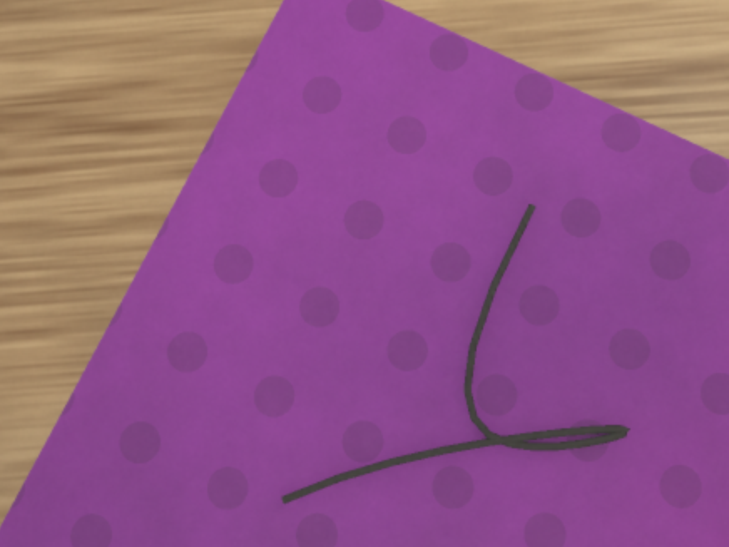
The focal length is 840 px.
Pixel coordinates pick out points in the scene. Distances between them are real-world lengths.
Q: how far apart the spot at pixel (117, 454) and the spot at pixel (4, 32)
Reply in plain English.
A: ~0.21 metres
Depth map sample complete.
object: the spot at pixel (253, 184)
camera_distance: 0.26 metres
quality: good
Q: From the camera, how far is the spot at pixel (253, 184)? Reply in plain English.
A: 0.26 metres, as you mentioned.
